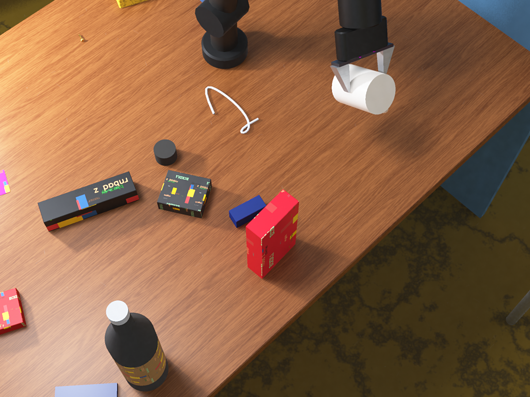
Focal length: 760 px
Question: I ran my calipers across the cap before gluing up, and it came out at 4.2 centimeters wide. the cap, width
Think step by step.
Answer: True size = 4.2 cm (from the question)
Answer: 4.2 cm
